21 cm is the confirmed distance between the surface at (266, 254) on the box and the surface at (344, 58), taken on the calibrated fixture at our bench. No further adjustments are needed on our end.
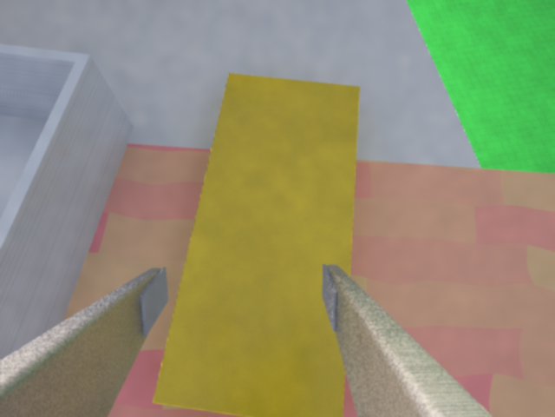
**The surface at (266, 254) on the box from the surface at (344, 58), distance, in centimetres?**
21 cm

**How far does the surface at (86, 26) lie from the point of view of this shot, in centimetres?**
roughly 35.9 cm

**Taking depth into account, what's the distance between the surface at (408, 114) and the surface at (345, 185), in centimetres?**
roughly 10.8 cm

